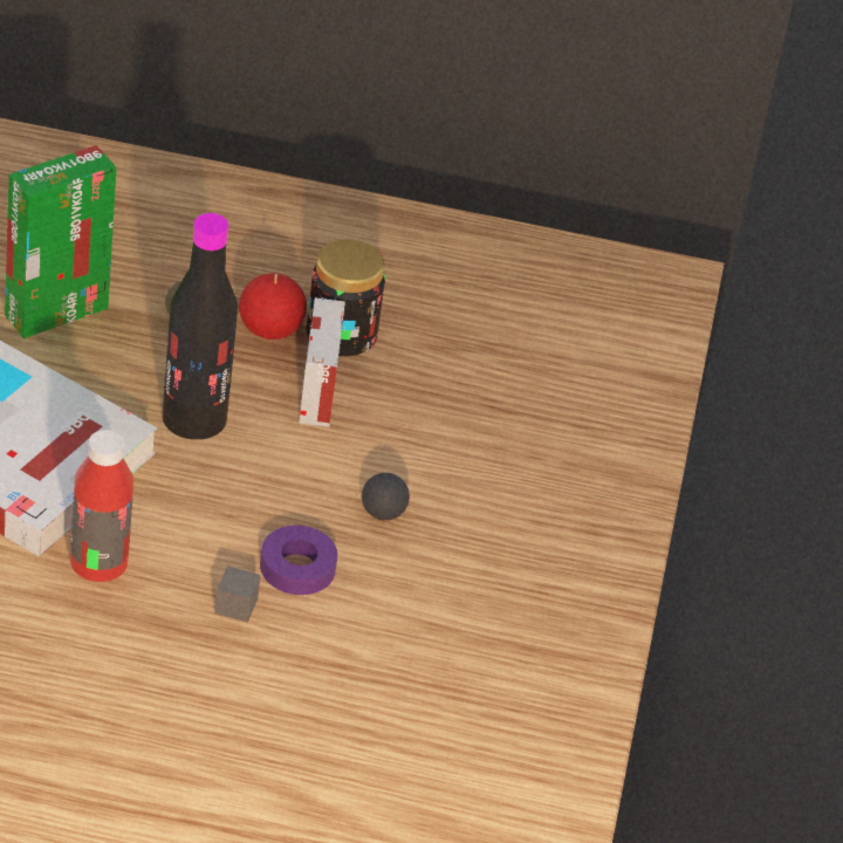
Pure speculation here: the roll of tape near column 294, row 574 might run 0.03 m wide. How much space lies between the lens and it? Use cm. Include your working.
Real span ≈ 6.6 cm
Endpoints: (260, 560), (336, 560)
Span in the image = 336 - 260 = 76 px
Focal length ≈ 3220 px
Depth = focal length × real span / span in the image = 3220 × 6.6 / 76 = 279.6 cm
